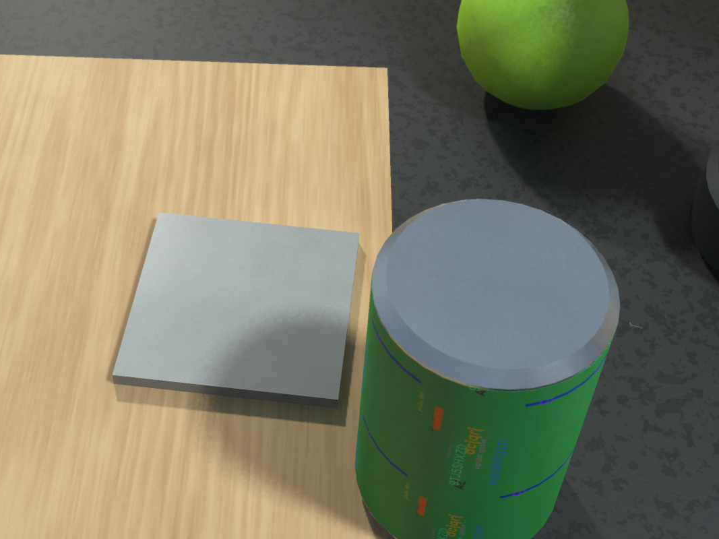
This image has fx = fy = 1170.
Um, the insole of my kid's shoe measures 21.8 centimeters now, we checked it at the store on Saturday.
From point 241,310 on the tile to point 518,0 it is 18.4 centimeters.
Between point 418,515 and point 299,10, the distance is 31.3 centimeters.
